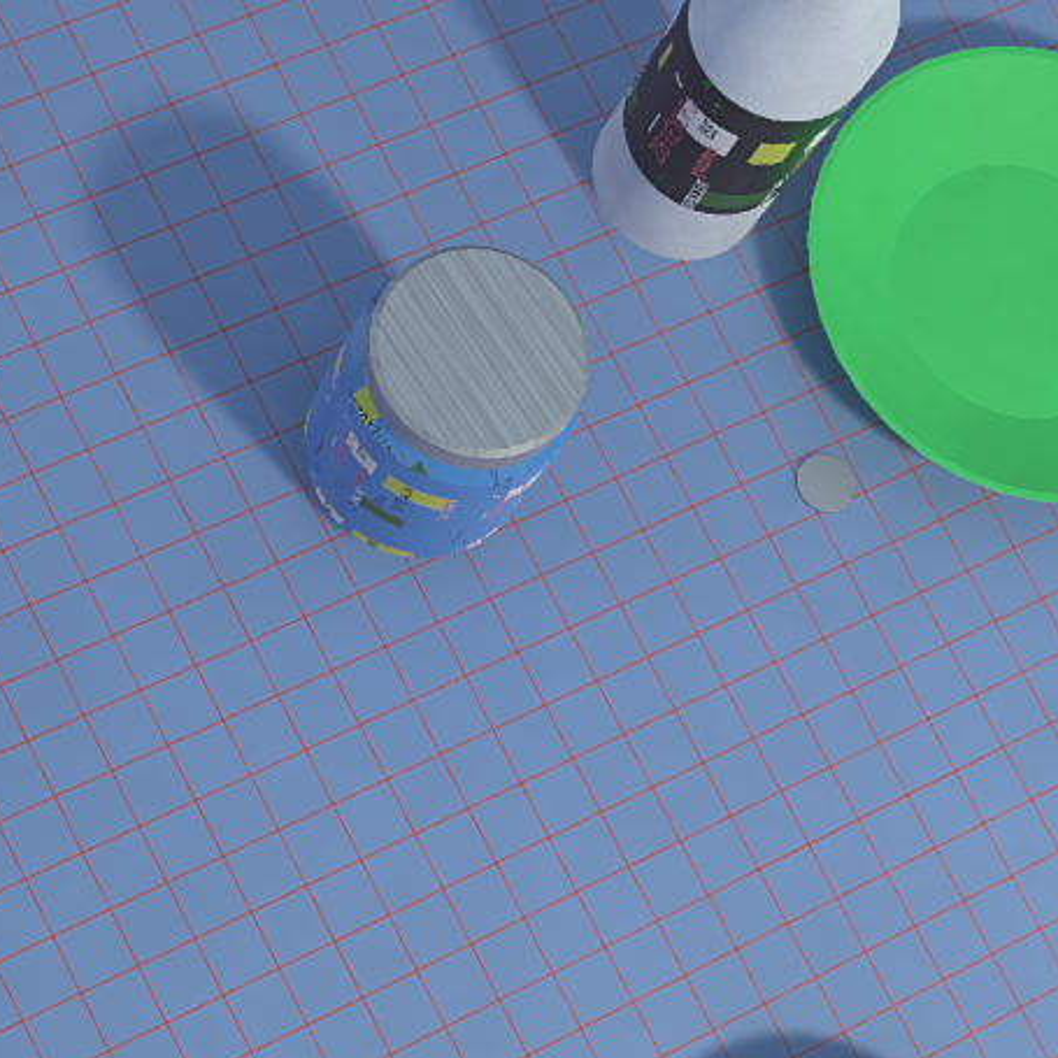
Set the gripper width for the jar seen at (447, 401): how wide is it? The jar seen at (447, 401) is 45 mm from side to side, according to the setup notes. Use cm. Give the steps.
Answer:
Real span ≈ 4.5 cm (your figure)
So the width is 4.5 cm.
